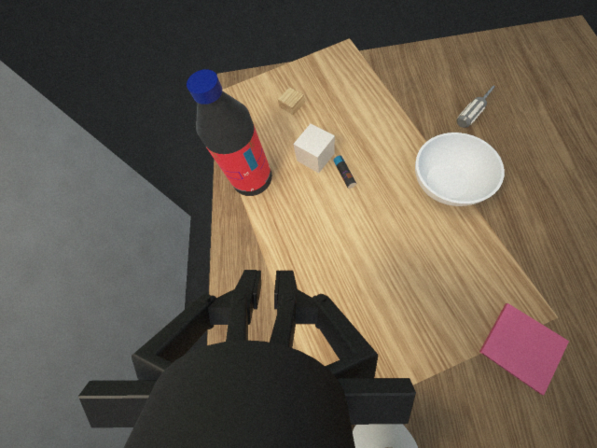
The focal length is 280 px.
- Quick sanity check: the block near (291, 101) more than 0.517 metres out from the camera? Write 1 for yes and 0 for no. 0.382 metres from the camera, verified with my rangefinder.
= 0
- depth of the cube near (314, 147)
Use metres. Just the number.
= 0.328
